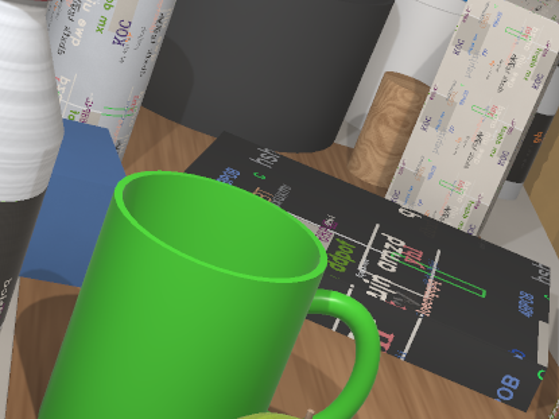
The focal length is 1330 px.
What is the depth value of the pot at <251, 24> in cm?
87.3 cm
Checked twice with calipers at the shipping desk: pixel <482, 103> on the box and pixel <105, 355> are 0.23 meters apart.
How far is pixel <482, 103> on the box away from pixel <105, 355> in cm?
23 cm
